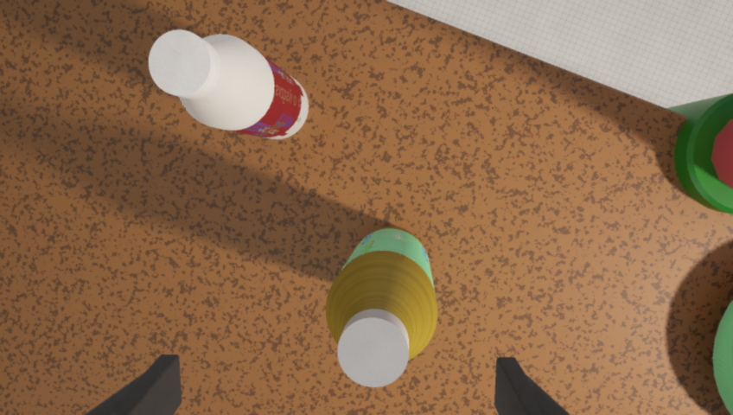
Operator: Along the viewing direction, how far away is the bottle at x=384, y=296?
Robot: 236 mm.
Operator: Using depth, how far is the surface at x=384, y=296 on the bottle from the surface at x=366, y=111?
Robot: 196 mm.
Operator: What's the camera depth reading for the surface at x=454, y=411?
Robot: 406 mm.
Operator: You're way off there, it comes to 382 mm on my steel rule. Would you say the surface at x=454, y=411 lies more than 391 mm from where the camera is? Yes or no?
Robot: No.
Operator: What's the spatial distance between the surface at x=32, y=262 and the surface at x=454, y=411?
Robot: 357 mm.
